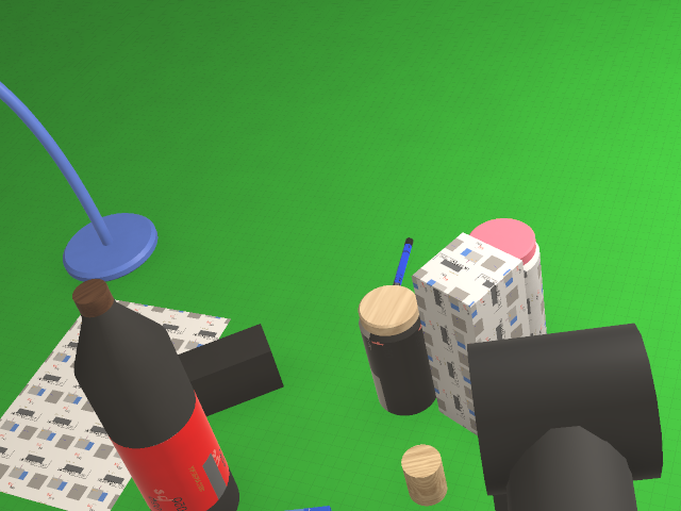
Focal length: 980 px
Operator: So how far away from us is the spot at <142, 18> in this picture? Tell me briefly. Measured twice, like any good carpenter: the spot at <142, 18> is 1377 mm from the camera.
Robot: 1377 mm.
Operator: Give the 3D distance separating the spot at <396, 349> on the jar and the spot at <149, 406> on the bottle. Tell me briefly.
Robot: Straight line: 185 mm.
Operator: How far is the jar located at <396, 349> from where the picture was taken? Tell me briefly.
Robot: 703 mm from the camera.
